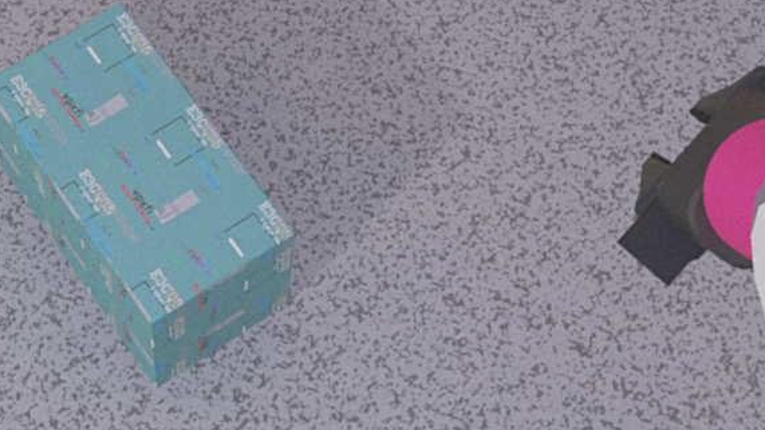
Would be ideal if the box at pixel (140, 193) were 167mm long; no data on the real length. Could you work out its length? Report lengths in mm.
145mm
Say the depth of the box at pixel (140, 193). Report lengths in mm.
797mm
